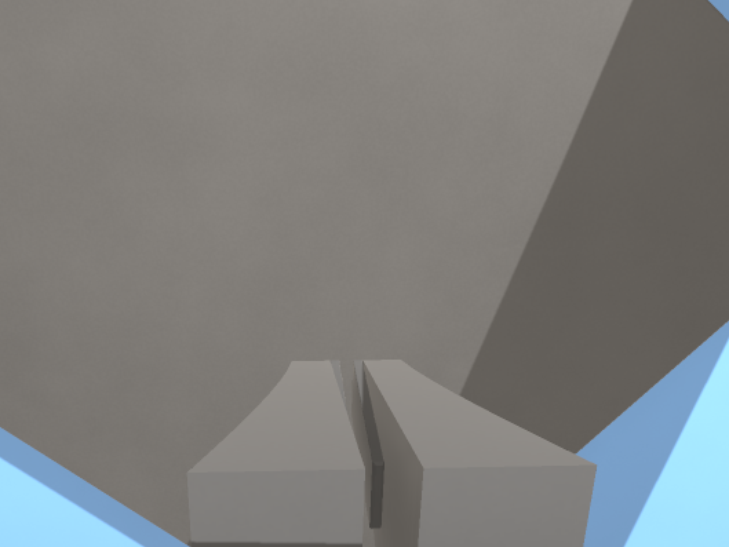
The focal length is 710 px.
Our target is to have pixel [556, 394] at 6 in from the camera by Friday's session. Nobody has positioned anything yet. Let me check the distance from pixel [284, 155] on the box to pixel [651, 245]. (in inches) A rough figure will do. I'd say 4 in.
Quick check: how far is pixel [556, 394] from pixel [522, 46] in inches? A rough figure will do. approx 4 in
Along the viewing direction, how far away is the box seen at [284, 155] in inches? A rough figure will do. That's 7 in.
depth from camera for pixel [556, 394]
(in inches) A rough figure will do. It's about 8 in away.
